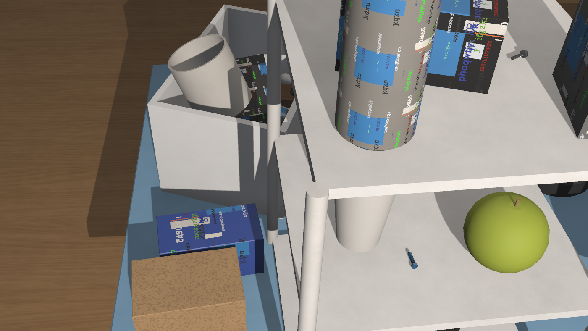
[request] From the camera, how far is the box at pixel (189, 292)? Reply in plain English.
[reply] Roughly 75.2 centimetres from the viewpoint.
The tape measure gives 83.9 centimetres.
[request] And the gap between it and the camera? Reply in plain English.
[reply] The answer is 83.9 centimetres.
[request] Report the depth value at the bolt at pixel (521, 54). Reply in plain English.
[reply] 64 centimetres.
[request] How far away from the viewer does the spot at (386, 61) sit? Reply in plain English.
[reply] The depth is 46.2 centimetres.
